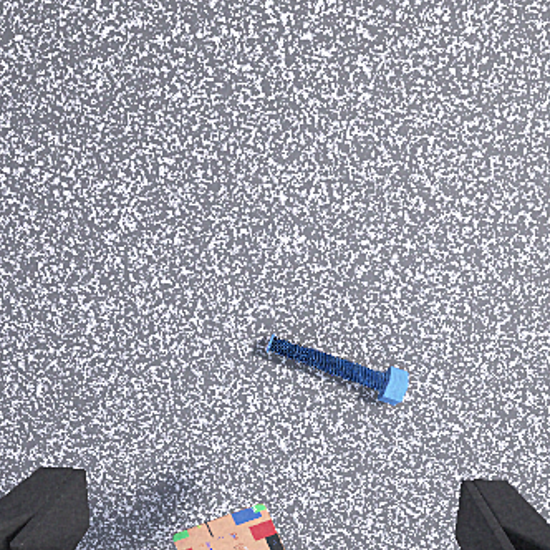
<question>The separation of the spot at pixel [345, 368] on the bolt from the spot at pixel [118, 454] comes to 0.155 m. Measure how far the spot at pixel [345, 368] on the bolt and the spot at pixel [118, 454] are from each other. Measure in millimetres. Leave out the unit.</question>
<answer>155</answer>
